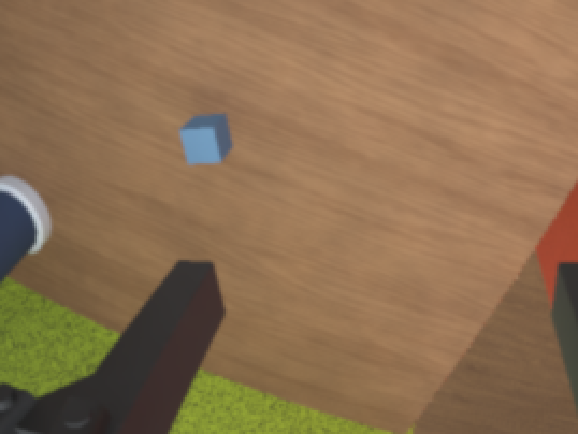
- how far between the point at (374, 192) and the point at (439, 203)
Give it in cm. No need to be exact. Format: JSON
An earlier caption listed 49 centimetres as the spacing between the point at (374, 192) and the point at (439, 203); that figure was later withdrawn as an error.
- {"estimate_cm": 6}
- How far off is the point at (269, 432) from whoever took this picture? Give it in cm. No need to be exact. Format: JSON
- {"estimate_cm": 61}
